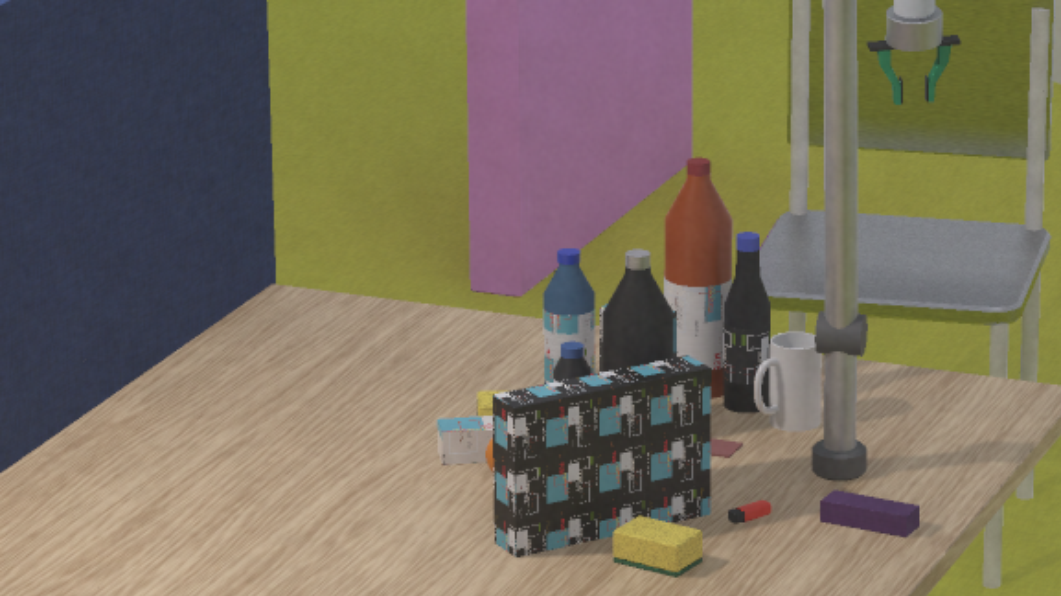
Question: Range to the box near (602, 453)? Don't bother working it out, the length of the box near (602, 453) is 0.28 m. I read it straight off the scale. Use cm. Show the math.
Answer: Real size ≈ 28.0 cm (as stated)
Edges: (493, 478), (710, 434)
Size in pixels = √((710 − 493)² + (478 − 434)²) = 221 px
Focal length ≈ 4350 px
Distance = focal length × real size / size in pixels = 4350 × 28.0 / 221 = 551.1 cm
